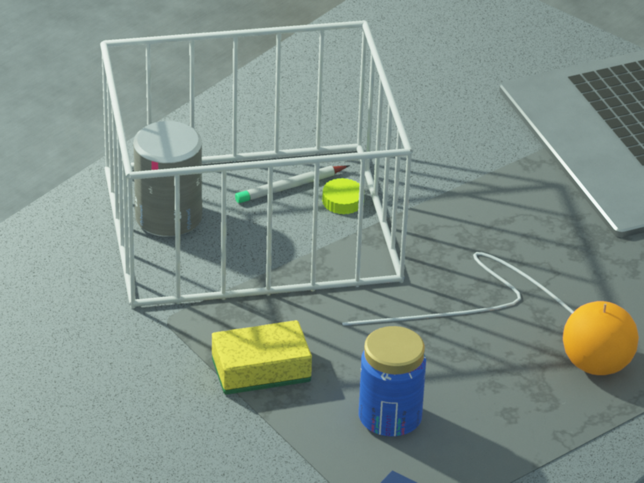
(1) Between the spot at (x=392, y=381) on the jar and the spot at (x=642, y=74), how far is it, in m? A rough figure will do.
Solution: 0.7
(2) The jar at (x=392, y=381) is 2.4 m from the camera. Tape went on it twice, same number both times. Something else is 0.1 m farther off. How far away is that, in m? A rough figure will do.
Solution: 2.5
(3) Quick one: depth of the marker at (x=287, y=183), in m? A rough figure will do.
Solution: 2.8
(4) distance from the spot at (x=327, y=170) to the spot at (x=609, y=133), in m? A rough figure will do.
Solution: 0.3
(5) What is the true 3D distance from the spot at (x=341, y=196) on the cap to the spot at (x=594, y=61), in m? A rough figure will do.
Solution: 0.4
